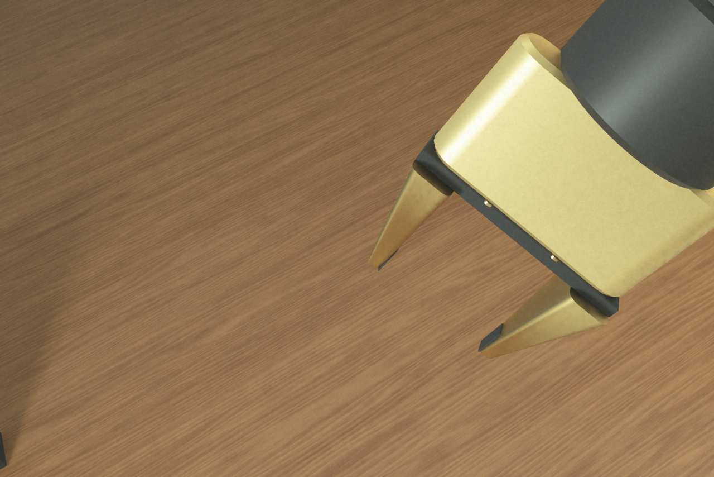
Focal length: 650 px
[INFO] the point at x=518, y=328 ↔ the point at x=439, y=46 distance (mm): 2048
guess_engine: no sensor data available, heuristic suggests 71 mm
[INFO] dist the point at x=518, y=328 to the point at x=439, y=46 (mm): 2048
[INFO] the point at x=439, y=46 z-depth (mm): 2201
